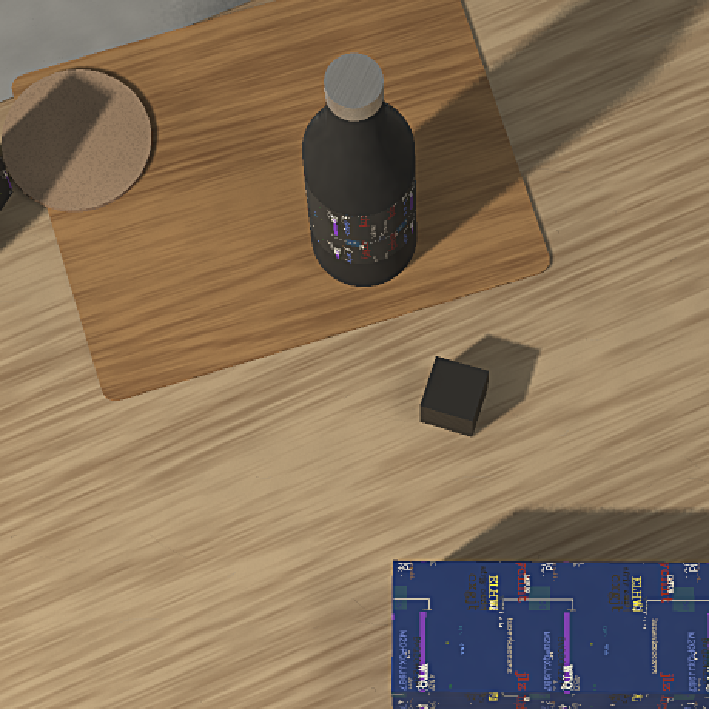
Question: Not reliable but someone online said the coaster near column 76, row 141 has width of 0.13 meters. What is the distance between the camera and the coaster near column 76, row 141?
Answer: 1.92 meters

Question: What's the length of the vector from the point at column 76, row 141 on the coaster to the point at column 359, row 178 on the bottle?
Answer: 0.24 meters

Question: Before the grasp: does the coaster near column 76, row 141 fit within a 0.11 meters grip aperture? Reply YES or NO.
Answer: YES

